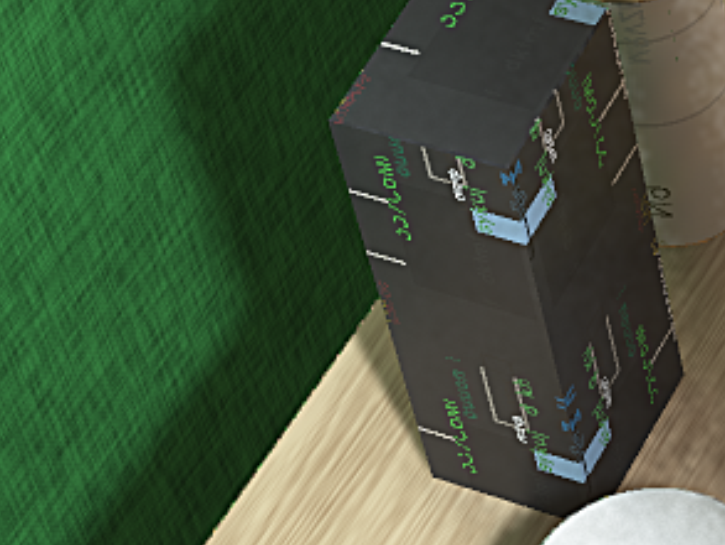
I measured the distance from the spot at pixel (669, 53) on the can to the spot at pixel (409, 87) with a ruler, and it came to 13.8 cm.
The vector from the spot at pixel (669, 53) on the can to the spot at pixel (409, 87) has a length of 13.8 cm.
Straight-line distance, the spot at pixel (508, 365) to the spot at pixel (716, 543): 11.6 cm.
